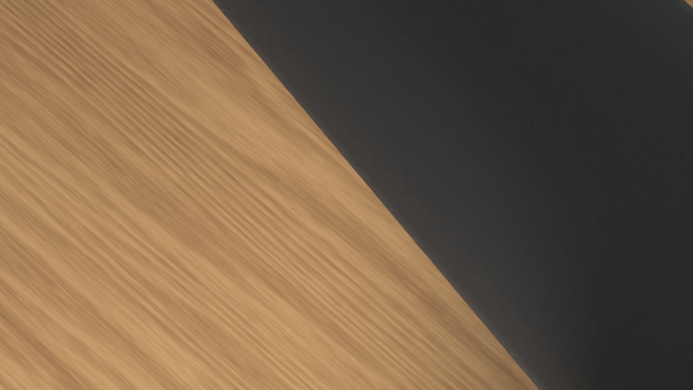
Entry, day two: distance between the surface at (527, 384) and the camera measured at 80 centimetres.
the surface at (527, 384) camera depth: 80 centimetres
